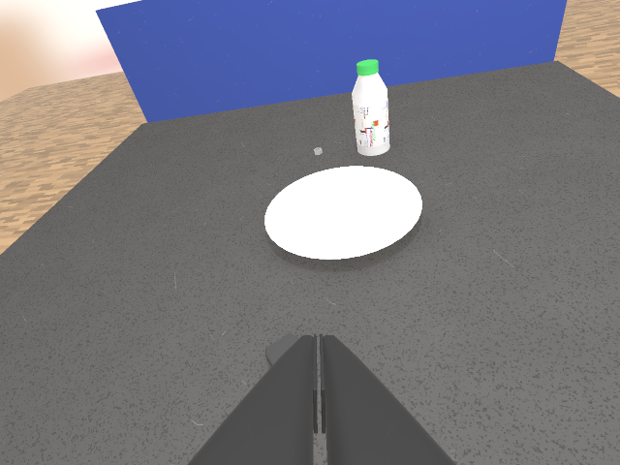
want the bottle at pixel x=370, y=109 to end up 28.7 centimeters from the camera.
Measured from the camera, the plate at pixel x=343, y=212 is 46.3 centimeters away.
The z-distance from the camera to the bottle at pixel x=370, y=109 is 52.8 centimeters.
